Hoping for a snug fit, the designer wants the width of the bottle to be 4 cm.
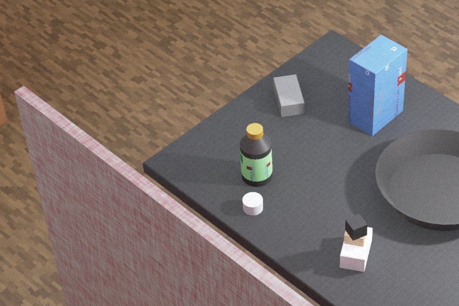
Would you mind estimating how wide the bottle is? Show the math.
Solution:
Depth ≈ 219.7 cm
Endpoints: (240, 155), (271, 154)
Size in pixels = sqrt((271 - 240)^2 + (155 - 154)^2) = 31 px
Focal length ≈ 1200 px
Actual size = depth * size in pixels / focal length = 219.7 * 31 / 1200 = 5.7 cm
